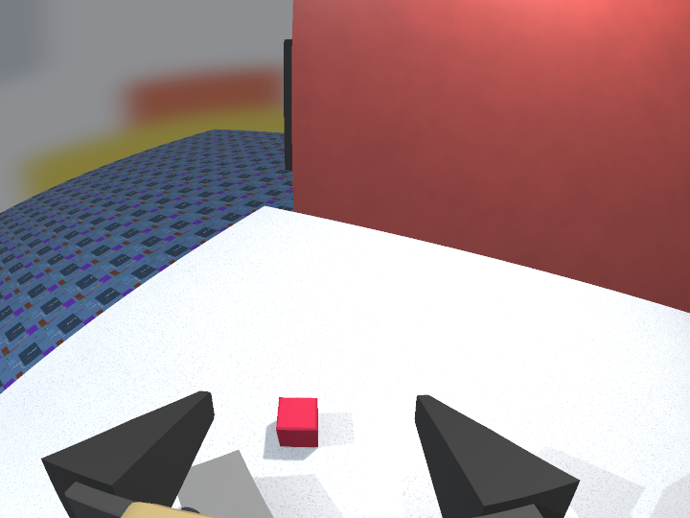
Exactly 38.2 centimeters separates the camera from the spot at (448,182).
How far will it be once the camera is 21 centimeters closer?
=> That would be 17.2 centimeters.
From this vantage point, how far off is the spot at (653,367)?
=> The depth is 18.3 centimeters.
